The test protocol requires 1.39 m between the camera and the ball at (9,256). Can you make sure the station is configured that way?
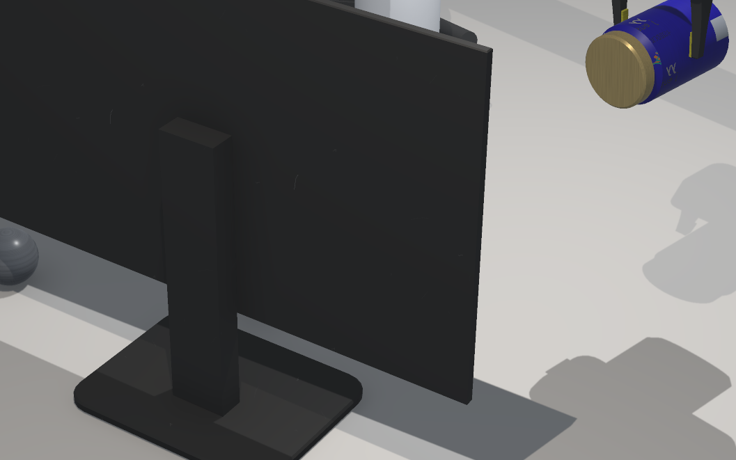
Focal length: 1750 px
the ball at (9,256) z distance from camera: 1.68 m
